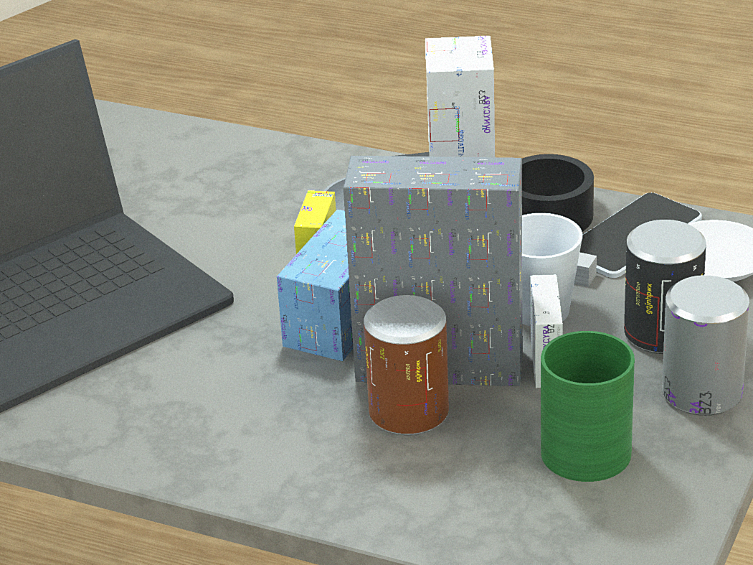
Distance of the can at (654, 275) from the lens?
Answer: Measured from the camera, the can at (654, 275) is 6.2 ft away.
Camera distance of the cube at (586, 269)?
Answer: The cube at (586, 269) has a depth from the camera of 6.6 ft.
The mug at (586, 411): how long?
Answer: The true length of the mug at (586, 411), not its pixel size, is 0.4 ft.
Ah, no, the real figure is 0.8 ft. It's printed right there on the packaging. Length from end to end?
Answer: The span of the mug at (586, 411) along its longest direction is 0.8 ft.
